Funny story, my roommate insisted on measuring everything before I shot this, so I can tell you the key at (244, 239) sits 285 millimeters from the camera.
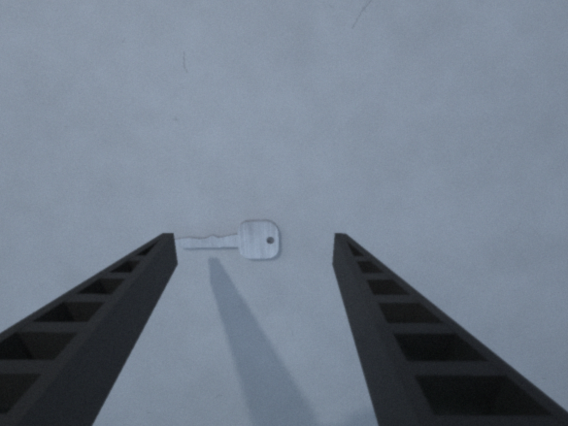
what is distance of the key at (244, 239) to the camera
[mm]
285 millimeters
